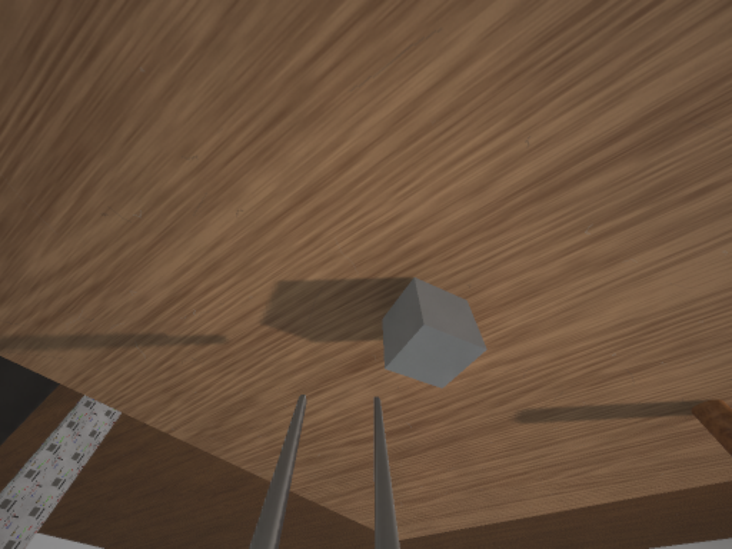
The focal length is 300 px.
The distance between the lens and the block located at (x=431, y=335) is 12 centimeters.
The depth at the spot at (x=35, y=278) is 14 centimeters.
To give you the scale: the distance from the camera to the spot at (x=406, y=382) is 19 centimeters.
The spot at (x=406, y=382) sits 19 centimeters from the camera.
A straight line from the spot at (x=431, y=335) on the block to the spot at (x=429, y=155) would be 7 centimeters long.
